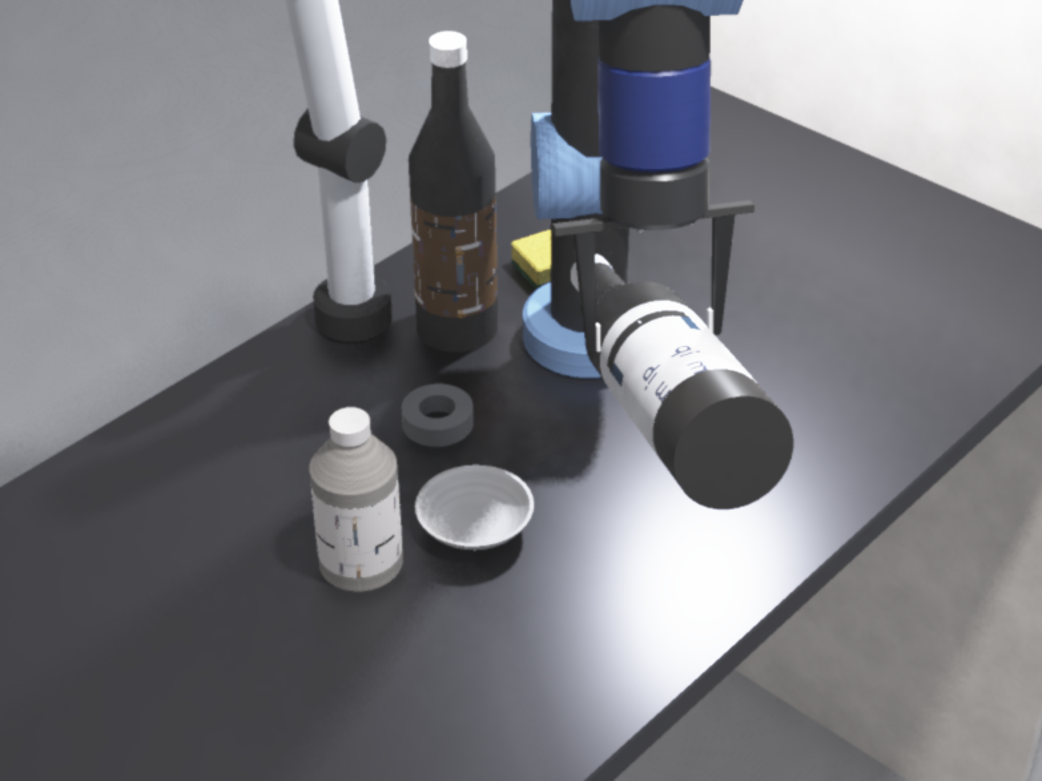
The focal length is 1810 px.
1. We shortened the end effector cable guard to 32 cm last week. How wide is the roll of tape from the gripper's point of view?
About 6 cm across.
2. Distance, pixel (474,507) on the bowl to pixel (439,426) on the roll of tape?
About 9 cm, straight-line.
